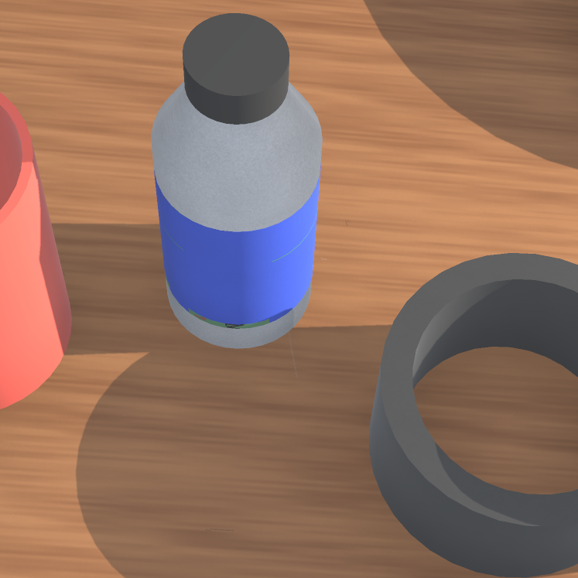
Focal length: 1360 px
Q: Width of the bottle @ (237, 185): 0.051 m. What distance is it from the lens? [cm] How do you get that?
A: Real span = 5.1 cm (as stated)
Opposite edges: (155, 188), (319, 173)
Span in pixels = √((319 - 155)² + (188 - 173)²) = 165 px
Distance = focal length · real span / span in pixels = 1360 · 5.1 / 165 = 42.0 cm
